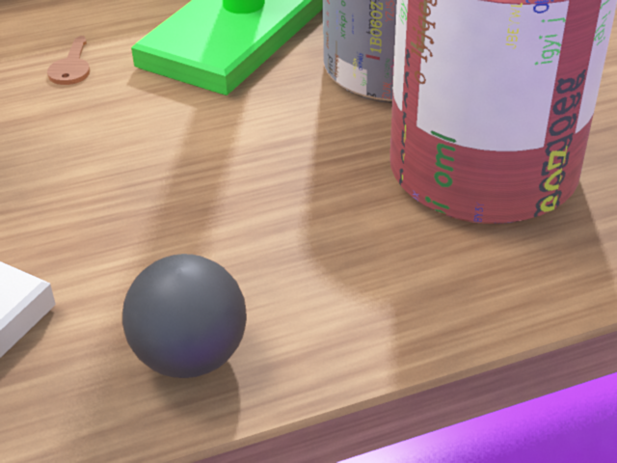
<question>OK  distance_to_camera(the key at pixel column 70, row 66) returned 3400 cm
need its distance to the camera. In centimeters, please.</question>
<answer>3400 cm can't be right. It looks like about 49.8 cm.</answer>
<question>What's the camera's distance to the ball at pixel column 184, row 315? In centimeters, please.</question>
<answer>31.8 cm</answer>
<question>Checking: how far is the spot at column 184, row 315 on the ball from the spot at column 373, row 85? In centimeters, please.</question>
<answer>18.9 cm</answer>
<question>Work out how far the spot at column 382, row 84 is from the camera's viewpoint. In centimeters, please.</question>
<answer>46.2 cm</answer>
